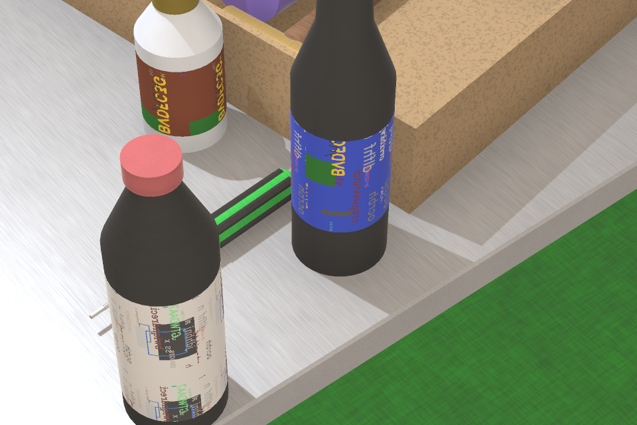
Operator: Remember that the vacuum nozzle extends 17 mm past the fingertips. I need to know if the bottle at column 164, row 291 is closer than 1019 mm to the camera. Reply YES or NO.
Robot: YES
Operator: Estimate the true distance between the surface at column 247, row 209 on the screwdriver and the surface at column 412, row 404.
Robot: 966 mm
